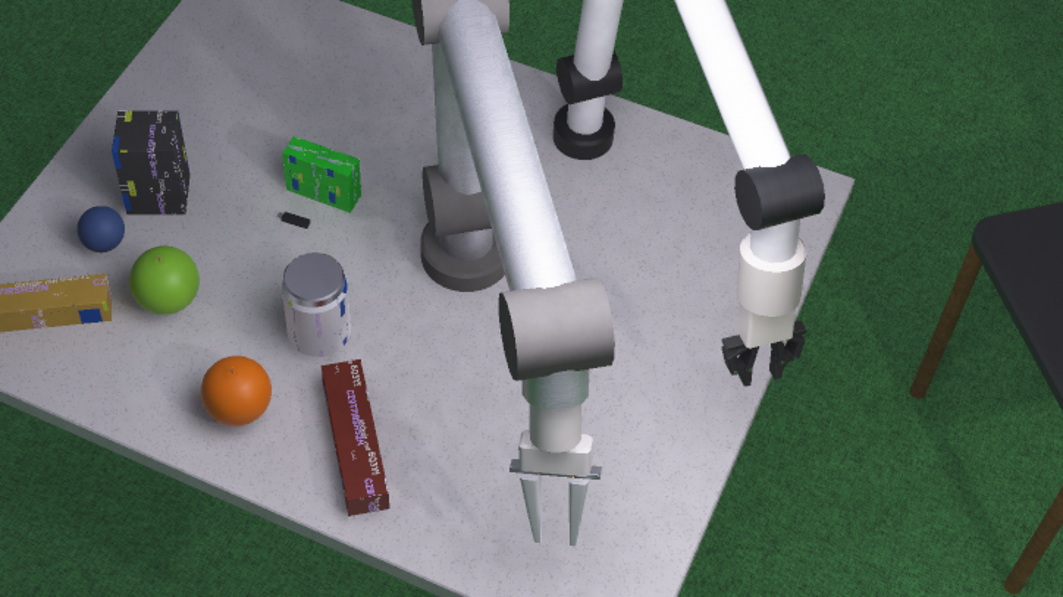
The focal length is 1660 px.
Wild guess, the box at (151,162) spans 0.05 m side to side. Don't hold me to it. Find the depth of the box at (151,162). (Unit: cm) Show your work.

True span: about 8.7 cm
Edge pixels: (115, 162), (187, 162)
Apparent span = 187 - 115 = 72 px
Depth = focal length * true span / apparent span = 1660 * 8.7 / 72 = 200.6 cm
